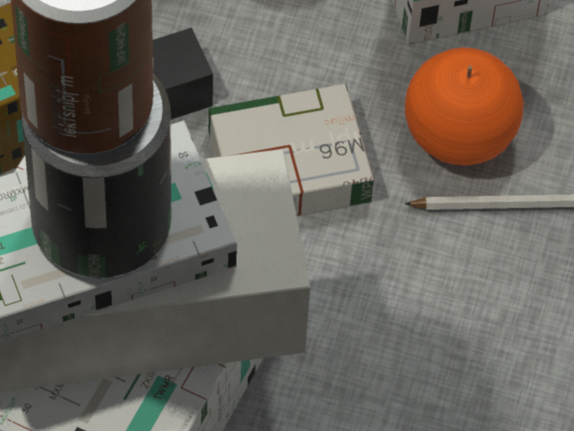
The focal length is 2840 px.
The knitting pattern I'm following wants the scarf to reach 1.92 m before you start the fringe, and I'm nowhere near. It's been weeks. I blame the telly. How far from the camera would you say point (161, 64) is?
1.73 m.
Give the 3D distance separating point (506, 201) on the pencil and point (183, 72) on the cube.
0.21 m.
